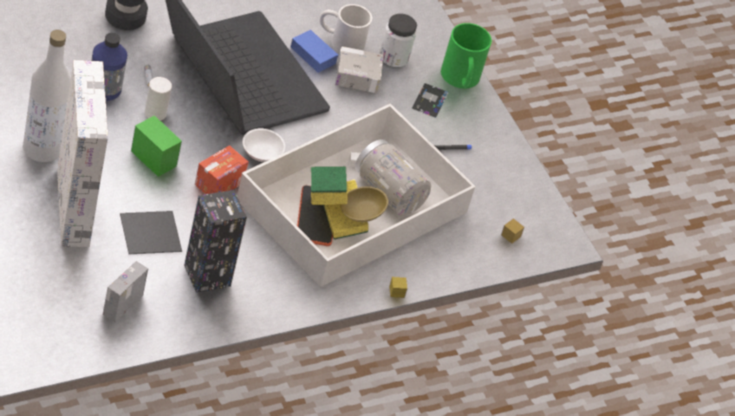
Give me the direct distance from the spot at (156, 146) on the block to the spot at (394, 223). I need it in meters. It comes to 0.49 metres.
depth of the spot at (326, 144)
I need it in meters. Maybe 5.03 metres.
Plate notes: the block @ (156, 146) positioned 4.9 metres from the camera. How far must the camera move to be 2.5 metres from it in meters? That would be 2.4 metres.
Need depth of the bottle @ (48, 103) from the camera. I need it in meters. The depth is 4.8 metres.
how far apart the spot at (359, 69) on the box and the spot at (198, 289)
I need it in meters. It comes to 0.69 metres.
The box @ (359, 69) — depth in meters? Depth: 5.2 metres.
